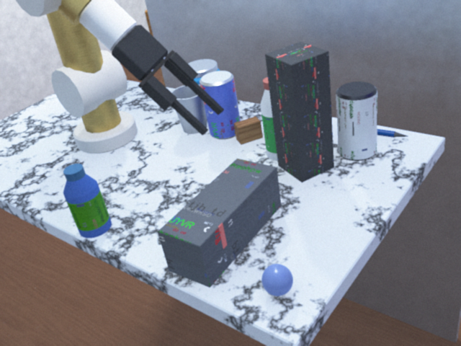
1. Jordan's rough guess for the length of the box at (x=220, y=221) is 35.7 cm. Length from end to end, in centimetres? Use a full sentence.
The true length of the box at (x=220, y=221), not its pixel size, is 20.9 cm.
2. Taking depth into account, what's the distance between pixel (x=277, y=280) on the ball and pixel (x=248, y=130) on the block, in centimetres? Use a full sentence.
The direct distance between pixel (x=277, y=280) on the ball and pixel (x=248, y=130) on the block works out to 40.9 cm.
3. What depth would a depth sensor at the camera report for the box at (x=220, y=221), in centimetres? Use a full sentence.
The z-distance from the camera to the box at (x=220, y=221) is 65.5 cm.
